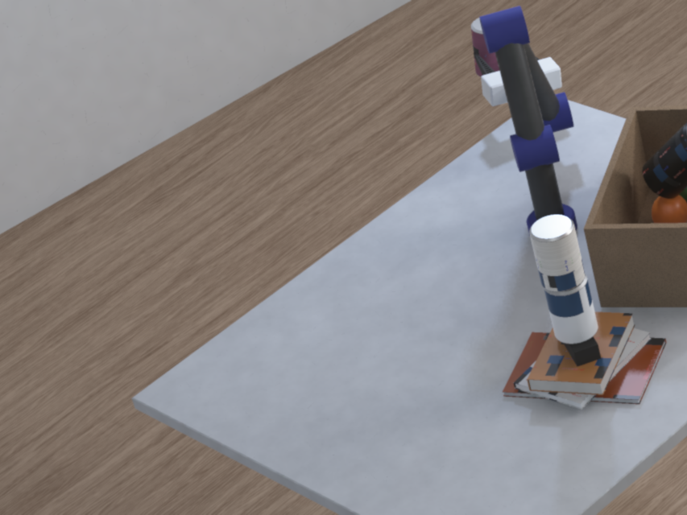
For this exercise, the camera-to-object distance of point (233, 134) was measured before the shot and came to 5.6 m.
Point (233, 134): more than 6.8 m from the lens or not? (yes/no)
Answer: no
